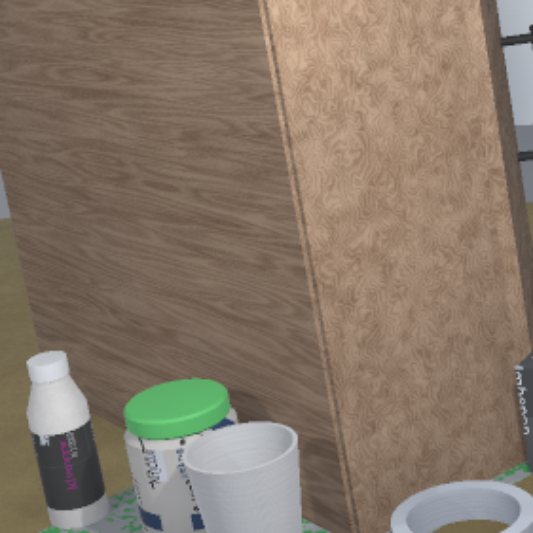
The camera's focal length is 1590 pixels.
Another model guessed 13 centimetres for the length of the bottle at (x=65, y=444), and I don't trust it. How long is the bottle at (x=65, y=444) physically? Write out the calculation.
Depth ≈ 118.9 cm
Edges: (45, 354), (81, 526)
Apparent span = sqrt((81 - 45)^2 + (526 - 354)^2) = 176 px
Actual span = depth * apparent span / focal length = 118.9 * 176 / 1590 = 13.2 cm
